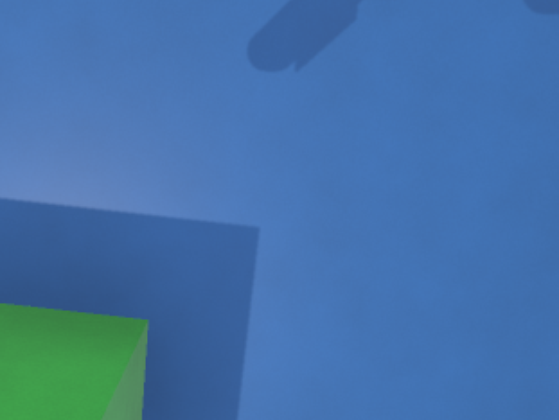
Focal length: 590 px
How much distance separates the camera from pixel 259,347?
20.4 cm

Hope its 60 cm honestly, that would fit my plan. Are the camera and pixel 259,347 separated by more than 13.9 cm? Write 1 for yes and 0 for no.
1

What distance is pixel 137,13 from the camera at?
17.7 cm

